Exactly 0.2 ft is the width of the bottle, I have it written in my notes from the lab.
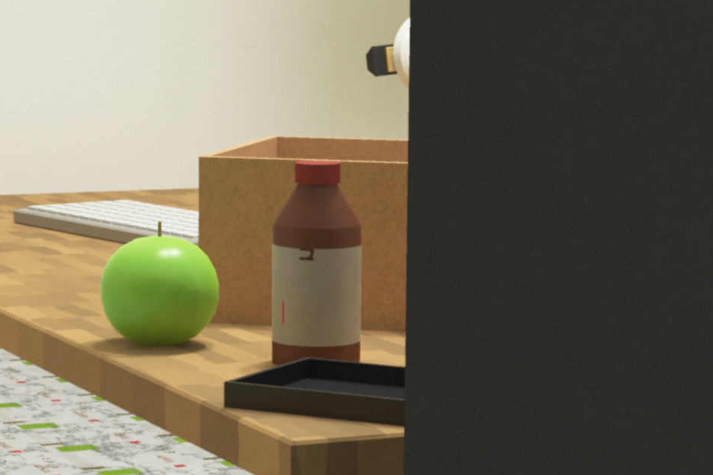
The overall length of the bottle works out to 0.4 ft.
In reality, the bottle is 0.2 ft wide.
